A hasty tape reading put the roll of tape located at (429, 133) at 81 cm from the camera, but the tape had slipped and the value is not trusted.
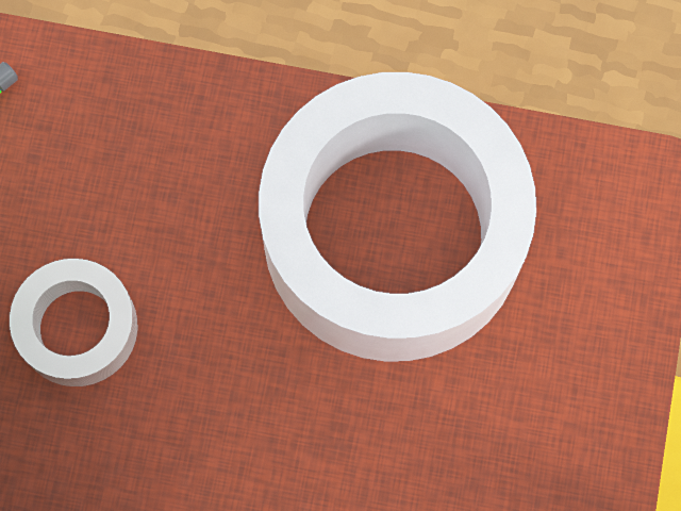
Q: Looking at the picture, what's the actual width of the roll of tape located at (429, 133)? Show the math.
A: Depth ≈ 64.9 cm
Opposite edges: (260, 216), (534, 216)
Apparent size = 534 − 260 = 274 px
Focal length ≈ 1620 px
True size = depth × apparent size / focal length = 64.9 × 274 / 1620 = 11.0 cm
